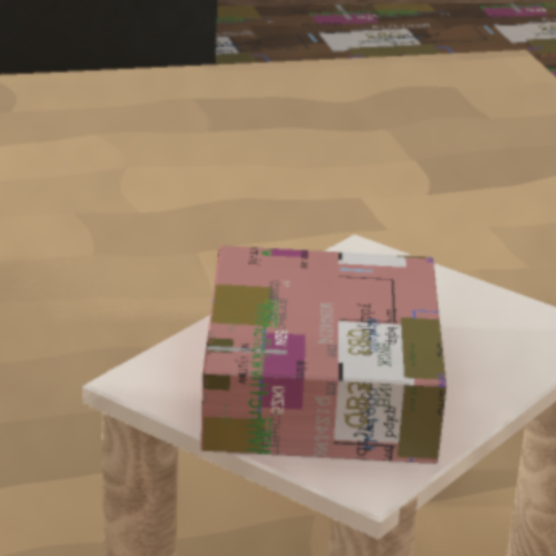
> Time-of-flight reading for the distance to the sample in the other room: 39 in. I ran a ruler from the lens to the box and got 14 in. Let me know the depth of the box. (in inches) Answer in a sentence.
The depth is 14 in.
